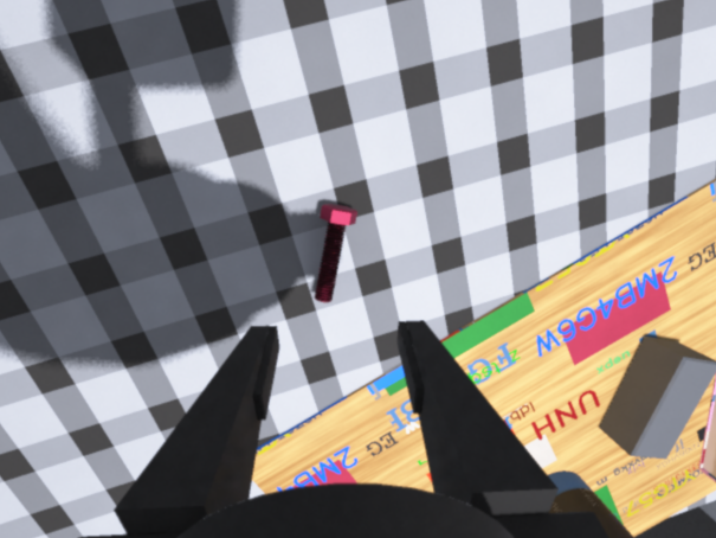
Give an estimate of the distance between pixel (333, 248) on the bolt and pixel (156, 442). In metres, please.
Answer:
0.154 m
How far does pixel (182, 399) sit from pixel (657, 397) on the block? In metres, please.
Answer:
0.283 m
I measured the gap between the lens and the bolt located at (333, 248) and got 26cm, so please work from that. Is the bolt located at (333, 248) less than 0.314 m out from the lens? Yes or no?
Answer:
yes
